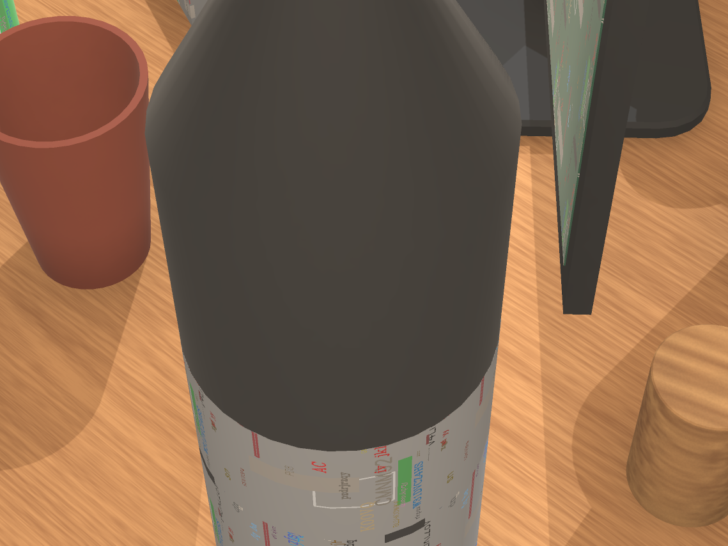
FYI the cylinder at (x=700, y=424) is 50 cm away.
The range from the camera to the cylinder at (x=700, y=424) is 50 cm.
